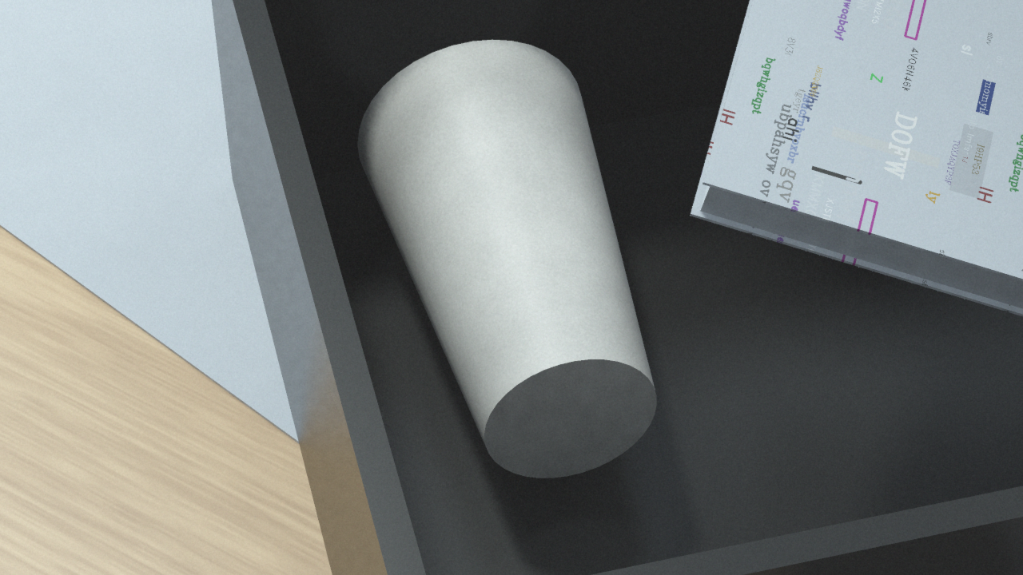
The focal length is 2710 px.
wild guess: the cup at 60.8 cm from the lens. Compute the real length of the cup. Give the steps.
Distance from the camera ≈ 72.8 cm
Edges: (449, 46), (559, 476)
Size in pixels = √((559 − 449)² + (476 − 46)²) = 444 px
Real size = distance from the camera × size in pixels / focal length = 72.8 × 444 / 2710 = 11.9 cm
